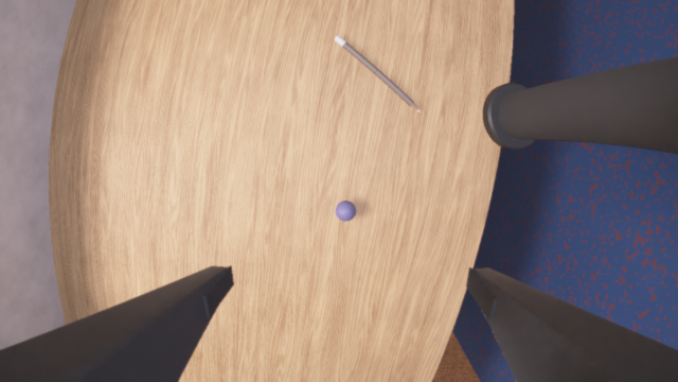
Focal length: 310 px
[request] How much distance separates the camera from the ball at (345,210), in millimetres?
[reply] About 371 millimeters.
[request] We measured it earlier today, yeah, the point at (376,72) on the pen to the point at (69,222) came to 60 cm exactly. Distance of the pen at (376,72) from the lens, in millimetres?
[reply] About 392 millimeters.
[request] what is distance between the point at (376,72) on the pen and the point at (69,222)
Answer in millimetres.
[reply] 600 millimeters.
